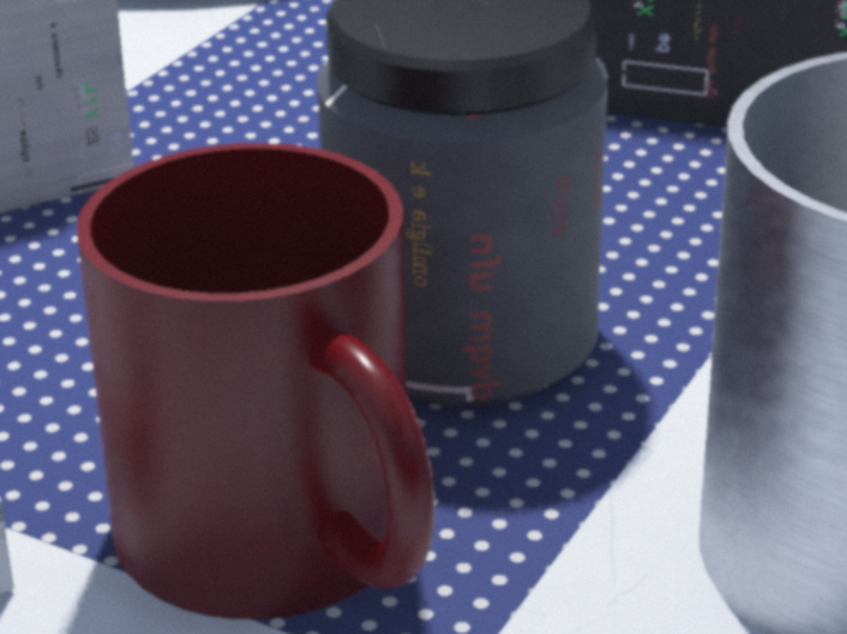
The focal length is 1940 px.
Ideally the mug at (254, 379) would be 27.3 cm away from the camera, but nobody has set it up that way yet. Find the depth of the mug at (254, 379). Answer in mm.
419
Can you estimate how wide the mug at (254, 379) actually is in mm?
71
